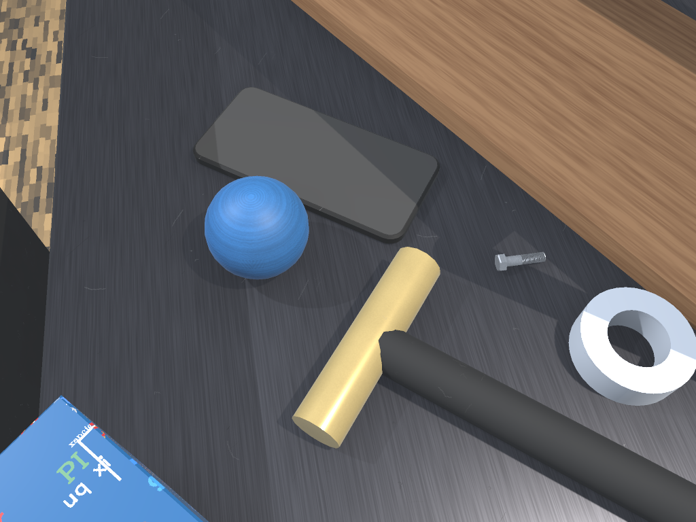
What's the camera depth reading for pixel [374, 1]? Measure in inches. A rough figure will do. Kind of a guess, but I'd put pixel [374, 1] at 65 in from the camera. 18 in
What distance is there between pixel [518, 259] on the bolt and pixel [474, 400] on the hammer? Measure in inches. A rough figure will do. 4 in
